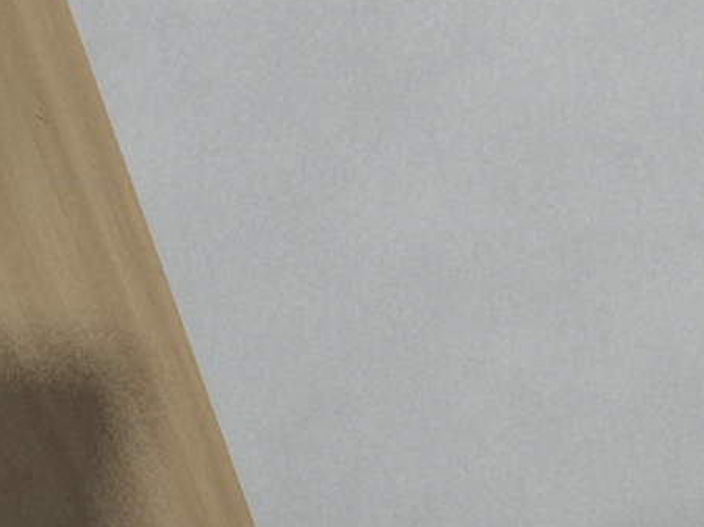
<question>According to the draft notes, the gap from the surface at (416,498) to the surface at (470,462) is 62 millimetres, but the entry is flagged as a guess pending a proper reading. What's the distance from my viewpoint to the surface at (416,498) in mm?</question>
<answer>122</answer>
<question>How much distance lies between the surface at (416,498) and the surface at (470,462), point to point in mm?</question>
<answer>10</answer>
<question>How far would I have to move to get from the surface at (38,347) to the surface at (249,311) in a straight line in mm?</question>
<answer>30</answer>
